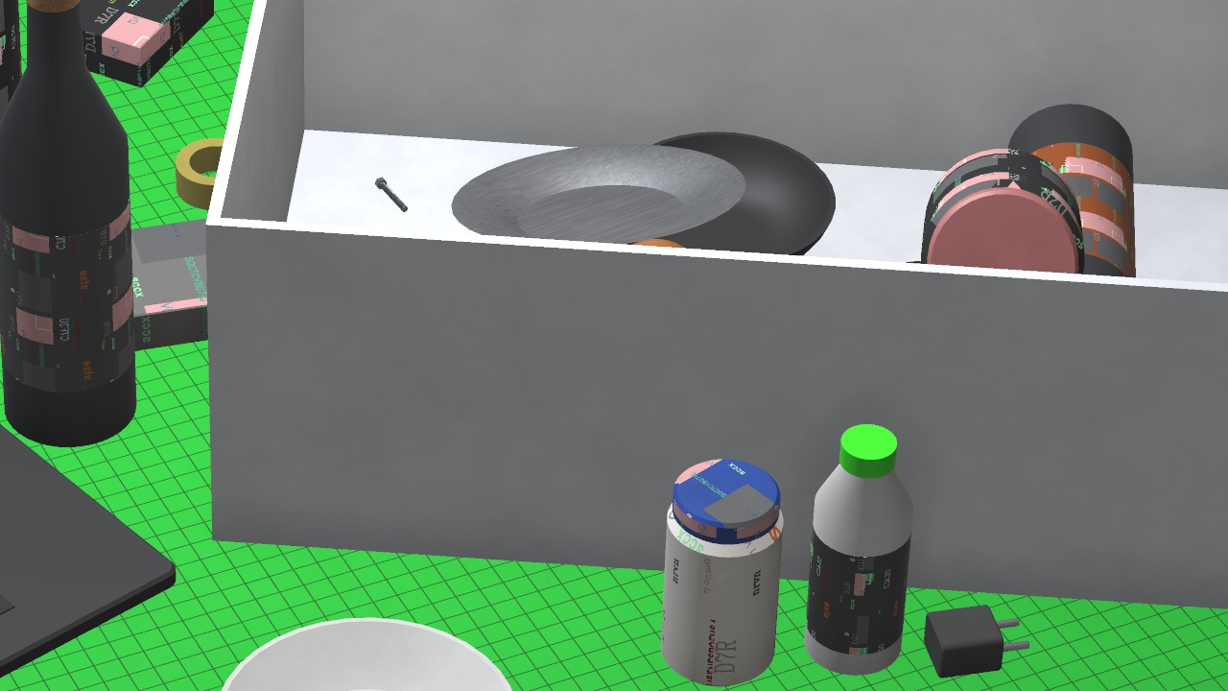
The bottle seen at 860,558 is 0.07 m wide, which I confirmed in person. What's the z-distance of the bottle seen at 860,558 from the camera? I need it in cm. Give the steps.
True size = 7.0 cm, as given
Edge pixels: (812, 545), (908, 553)
Apparent size = sqrt((908 - 812)^2 + (553 - 545)^2) = 96 px
Focal length ≈ 5120 px
Depth = focal length * true size / apparent size = 5120 * 7.0 / 96 = 373.3 cm
